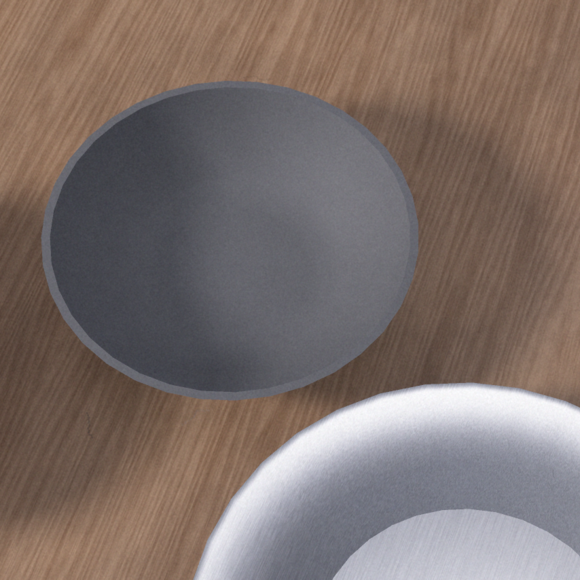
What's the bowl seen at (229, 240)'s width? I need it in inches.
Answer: 5.1
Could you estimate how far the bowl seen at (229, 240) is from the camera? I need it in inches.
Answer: 21.6
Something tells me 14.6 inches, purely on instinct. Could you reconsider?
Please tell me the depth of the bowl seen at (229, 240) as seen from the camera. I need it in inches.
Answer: 21.6
